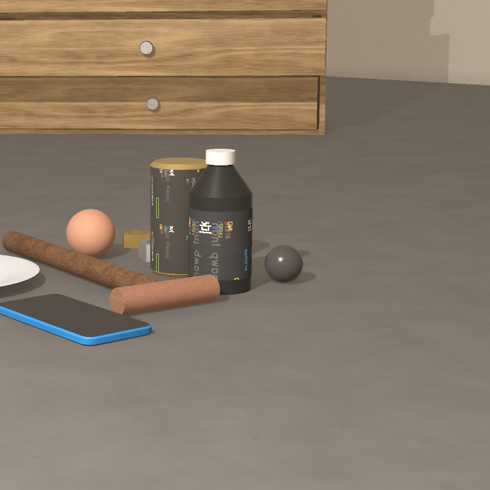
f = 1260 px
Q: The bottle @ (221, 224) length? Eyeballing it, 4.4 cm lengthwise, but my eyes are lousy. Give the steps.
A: Distance ≈ 126.3 cm
Edge pixels: (219, 286), (221, 149)
Size in the image = sqrt((221 - 219)^2 + (286 - 149)^2) = 137 px
Actual size = distance * size in the image / focal length = 126.3 * 137 / 1260 = 13.7 cm
